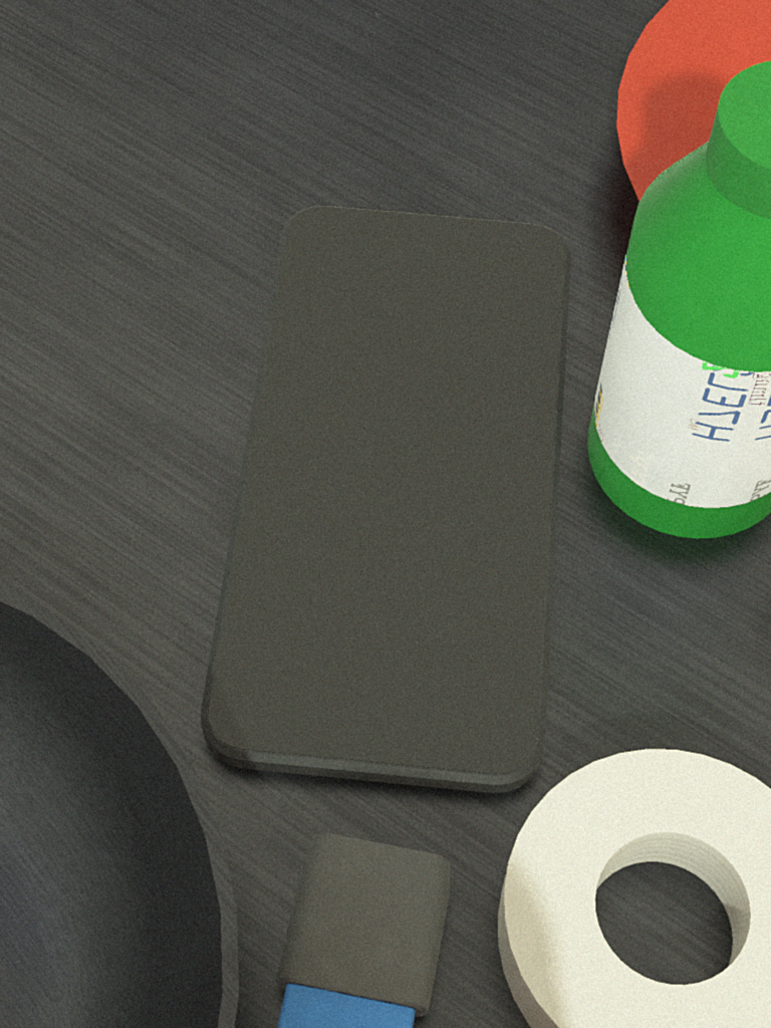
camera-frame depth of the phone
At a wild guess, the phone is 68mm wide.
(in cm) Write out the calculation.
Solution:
Physical span ≈ 7.7 cm
Opposite edges: (239, 484), (556, 511)
Span in the image = √((556 - 239)² + (511 - 484)²) = 318 px
Focal length ≈ 1650 px
Distance = focal length × physical span / span in the image = 1650 × 7.7 / 318 = 40.0 cm
